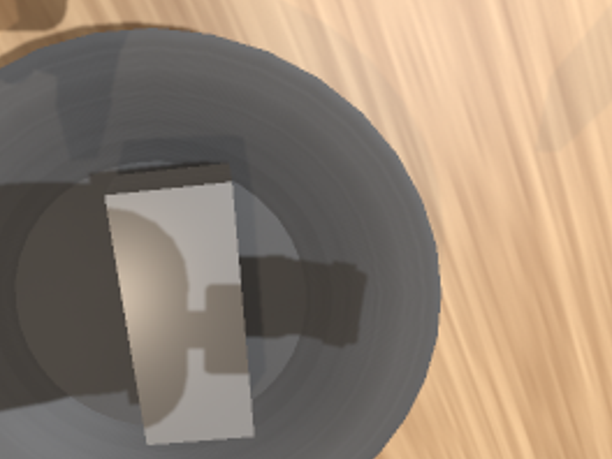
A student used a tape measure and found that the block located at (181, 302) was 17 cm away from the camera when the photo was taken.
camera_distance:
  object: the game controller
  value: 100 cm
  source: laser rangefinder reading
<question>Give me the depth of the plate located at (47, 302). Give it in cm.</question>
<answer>18.8 cm</answer>
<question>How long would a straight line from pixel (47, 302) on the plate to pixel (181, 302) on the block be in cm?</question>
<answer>4.8 cm</answer>
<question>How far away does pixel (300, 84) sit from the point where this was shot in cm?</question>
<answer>16.4 cm</answer>
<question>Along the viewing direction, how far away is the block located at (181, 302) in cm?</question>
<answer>17 cm</answer>
